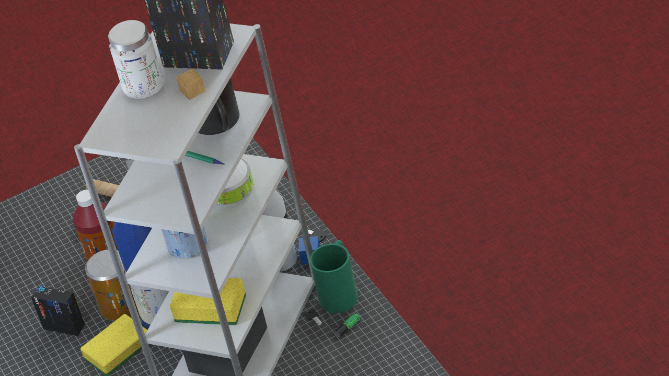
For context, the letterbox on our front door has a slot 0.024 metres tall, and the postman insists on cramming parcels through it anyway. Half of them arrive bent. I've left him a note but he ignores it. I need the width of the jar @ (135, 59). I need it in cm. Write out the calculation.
Depth ≈ 273.7 cm
Edges: (115, 65), (155, 53)
Span in the image = √((155 - 115)² + (65 - 53)²) = 42 px
Focal length ≈ 1880 px
Physical span = depth × span in the image / focal length = 273.7 × 42 / 1880 = 6.1 cm
